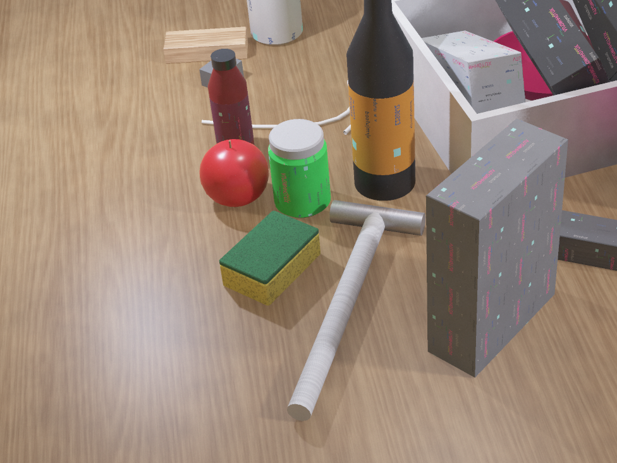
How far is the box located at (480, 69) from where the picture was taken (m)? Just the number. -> 1.37
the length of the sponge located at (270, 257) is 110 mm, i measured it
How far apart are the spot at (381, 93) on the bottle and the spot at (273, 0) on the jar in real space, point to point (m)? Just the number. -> 0.4
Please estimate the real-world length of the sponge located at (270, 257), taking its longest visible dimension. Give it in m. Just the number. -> 0.11
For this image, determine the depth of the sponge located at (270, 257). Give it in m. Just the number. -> 1.28
